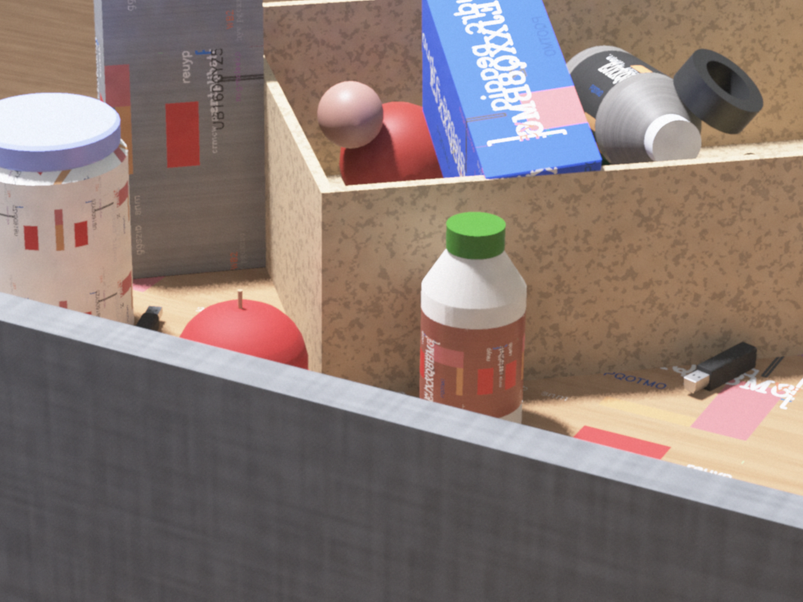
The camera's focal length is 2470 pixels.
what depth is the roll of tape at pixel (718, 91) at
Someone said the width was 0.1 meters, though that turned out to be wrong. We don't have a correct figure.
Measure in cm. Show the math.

Real size: about 5.1 cm
Opposite edges: (684, 62), (750, 120)
Size in the image = sqrt((750 - 684)^2 + (120 - 62)^2) = 88 px
Distance from the camera = focal length * real size / size in the image = 2470 * 5.1 / 88 = 143.1 cm
